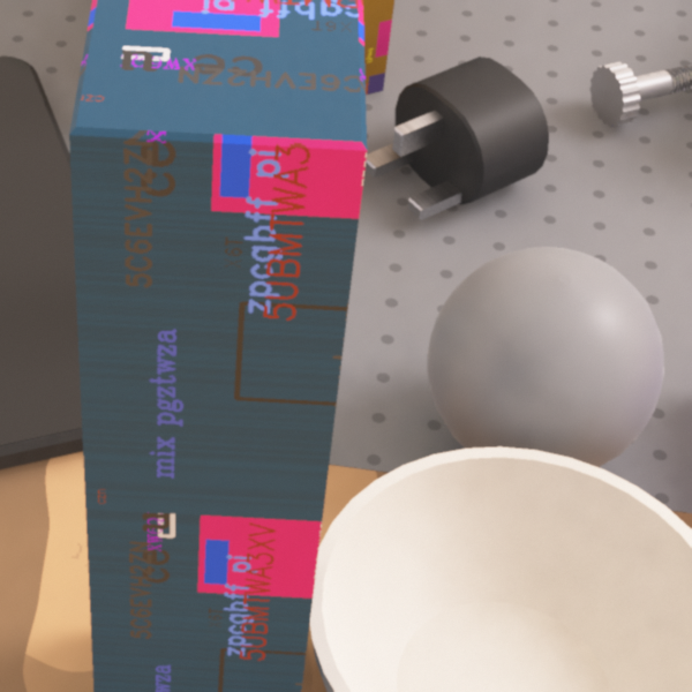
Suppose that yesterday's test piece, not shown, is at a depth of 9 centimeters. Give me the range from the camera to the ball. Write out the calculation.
Actual size ~ 5.5 cm
Opposite edges: (430, 336), (663, 369)
Apparent size = sqrt((663 - 430)**2 + (369 - 336)**2) = 235 px
Focal length ~ 1650 px
Depth = focal length * actual size / apparent size = 1650 * 5.5 / 235 = 38.6 cm
